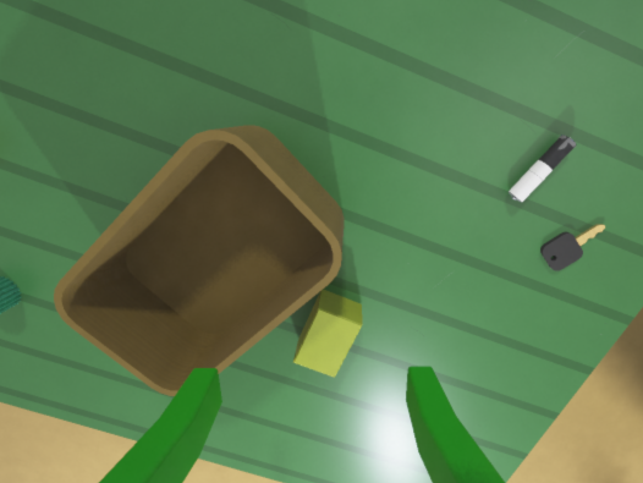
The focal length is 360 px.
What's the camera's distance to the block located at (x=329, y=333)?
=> Its depth is about 239mm.
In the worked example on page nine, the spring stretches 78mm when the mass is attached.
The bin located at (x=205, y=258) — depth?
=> About 256mm from the camera.
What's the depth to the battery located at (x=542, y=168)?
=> Looks like 209mm.
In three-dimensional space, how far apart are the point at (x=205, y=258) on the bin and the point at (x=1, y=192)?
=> Roughly 141mm.
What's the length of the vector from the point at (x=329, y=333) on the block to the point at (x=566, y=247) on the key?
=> 169mm or so.
